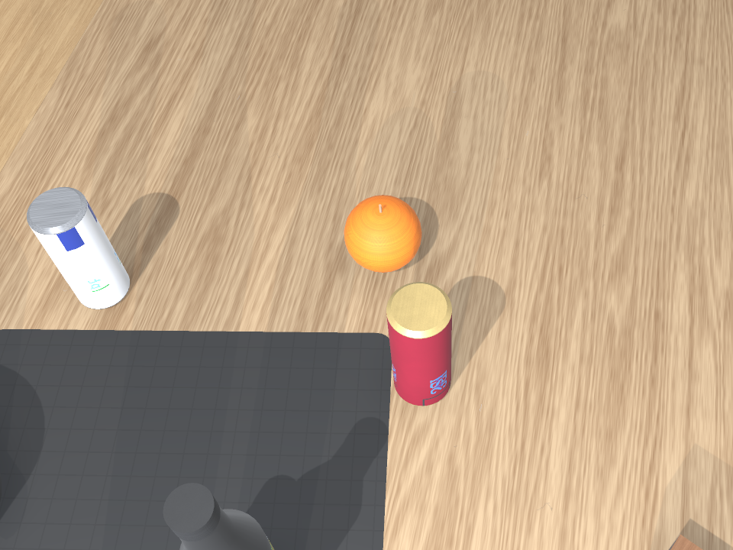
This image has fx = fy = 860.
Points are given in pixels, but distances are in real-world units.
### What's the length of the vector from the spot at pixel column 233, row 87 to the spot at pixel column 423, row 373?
About 0.48 m.

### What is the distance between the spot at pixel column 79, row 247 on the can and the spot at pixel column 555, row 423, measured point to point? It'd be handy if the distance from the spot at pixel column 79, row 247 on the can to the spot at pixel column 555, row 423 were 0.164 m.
About 0.457 m.

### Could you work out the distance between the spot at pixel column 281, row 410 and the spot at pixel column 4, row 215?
About 0.396 m.

